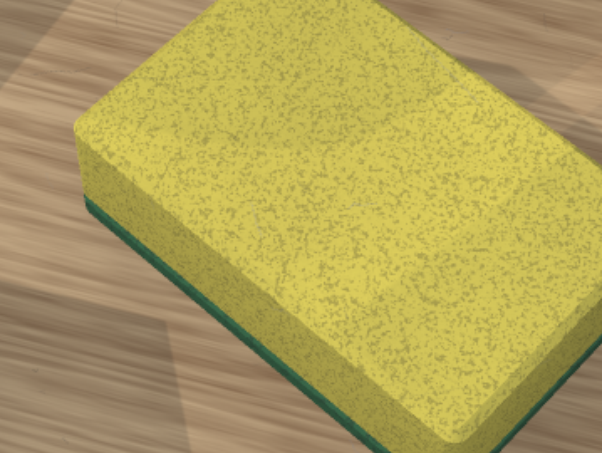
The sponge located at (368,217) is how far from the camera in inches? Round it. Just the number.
16
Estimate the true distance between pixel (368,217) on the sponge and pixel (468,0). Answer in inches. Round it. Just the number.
4
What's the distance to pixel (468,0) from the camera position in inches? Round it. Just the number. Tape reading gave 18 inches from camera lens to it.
18
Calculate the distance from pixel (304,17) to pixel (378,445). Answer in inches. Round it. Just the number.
4
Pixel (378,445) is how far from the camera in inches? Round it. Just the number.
16
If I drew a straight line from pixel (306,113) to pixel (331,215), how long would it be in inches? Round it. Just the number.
1
